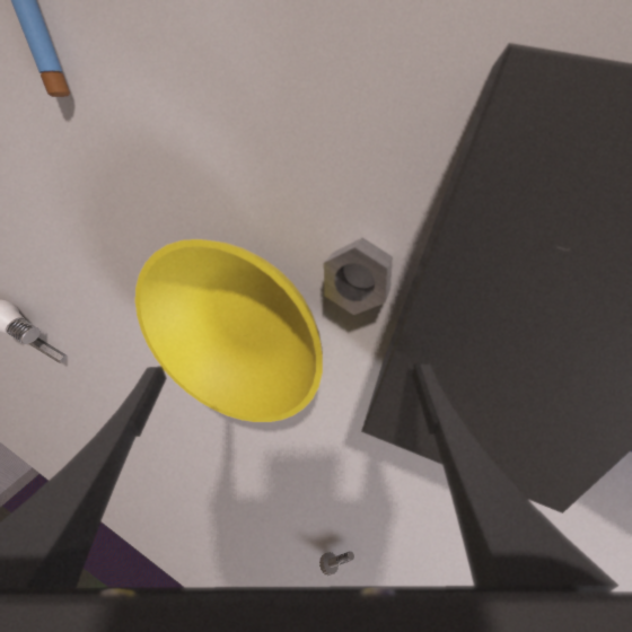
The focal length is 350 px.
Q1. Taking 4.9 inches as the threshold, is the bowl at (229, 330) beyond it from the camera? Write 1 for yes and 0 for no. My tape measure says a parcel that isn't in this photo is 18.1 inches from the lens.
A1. 1

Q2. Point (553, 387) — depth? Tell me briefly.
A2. Somewhere near 3.9 inches.

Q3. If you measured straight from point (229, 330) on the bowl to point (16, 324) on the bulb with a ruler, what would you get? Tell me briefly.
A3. The distance is about 6.7 inches.

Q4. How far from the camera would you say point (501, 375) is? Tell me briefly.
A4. Its depth is about 4.1 inches.

